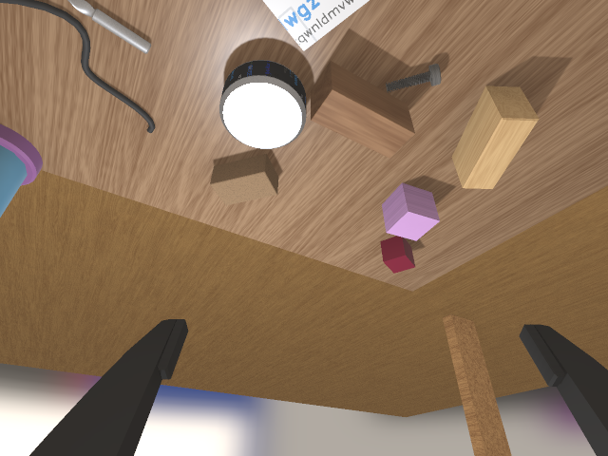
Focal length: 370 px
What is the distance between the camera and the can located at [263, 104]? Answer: 346 millimeters.
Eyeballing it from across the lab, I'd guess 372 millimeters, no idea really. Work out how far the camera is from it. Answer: 346 millimeters.
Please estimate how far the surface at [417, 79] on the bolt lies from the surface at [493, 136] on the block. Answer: 91 millimeters.
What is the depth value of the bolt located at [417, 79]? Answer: 348 millimeters.
